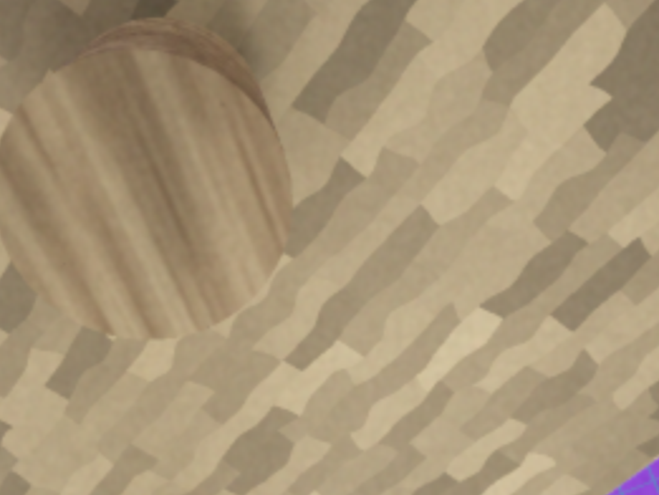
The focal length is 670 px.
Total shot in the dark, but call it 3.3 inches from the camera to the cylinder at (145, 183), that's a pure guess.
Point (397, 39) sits 7.6 inches from the camera.
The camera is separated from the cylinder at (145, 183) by 5.1 inches.
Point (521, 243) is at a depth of 8.8 inches.
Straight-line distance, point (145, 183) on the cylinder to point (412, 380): 5.5 inches.
